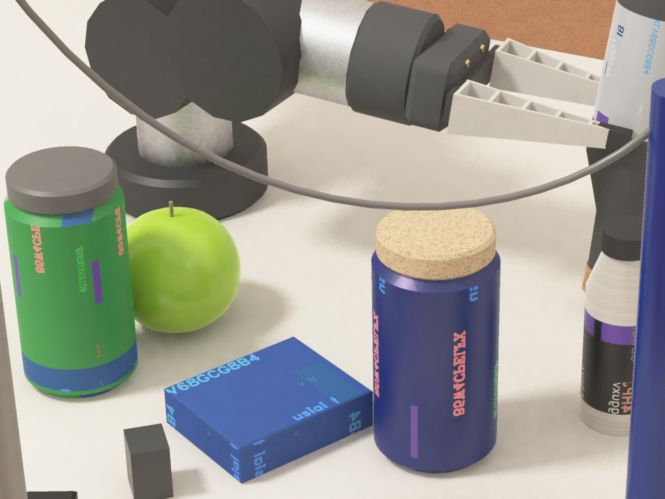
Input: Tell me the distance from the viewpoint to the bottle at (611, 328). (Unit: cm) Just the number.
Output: 104.7
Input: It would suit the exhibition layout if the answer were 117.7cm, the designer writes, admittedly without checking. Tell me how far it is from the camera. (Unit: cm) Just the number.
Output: 104.7
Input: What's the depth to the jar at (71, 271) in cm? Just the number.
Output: 108
